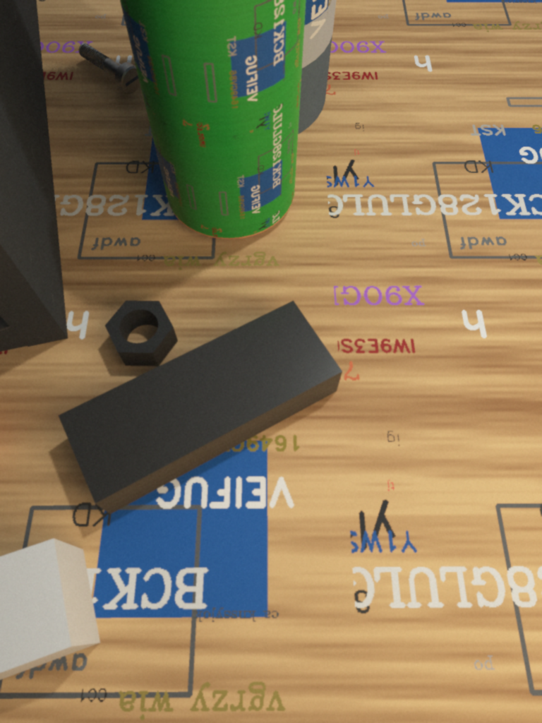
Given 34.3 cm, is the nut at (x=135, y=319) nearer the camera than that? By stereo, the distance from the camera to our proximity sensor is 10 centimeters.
Yes
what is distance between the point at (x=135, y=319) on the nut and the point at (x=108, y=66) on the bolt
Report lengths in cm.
17 cm
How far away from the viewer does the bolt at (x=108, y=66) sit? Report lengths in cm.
30.9 cm
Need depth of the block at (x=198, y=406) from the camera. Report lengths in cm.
20.6 cm
